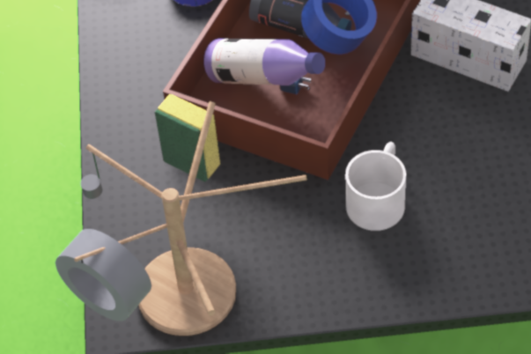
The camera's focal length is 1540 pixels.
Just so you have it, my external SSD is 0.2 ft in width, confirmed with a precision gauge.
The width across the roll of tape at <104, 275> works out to 0.4 ft.
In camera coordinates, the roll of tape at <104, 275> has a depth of 6.2 ft.
